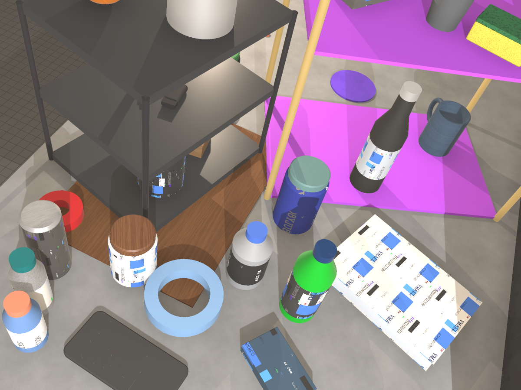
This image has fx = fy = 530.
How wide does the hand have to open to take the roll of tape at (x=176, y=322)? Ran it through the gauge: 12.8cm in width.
12.8cm.
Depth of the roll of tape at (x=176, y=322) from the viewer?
83.8cm.
